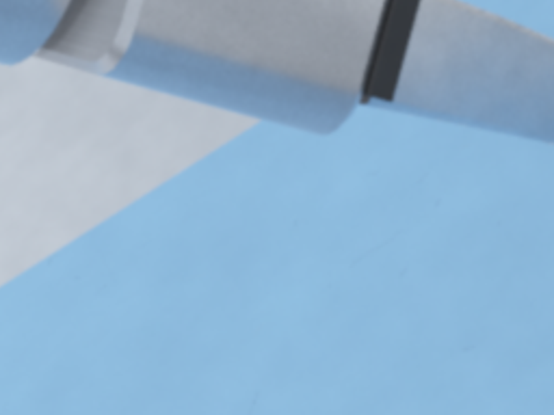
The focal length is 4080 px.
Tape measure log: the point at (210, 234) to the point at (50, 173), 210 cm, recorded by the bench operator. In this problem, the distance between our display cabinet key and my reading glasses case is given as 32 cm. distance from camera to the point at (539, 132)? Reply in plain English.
The depth is 91.5 cm.
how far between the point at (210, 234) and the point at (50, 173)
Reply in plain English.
Straight line: 210 cm.
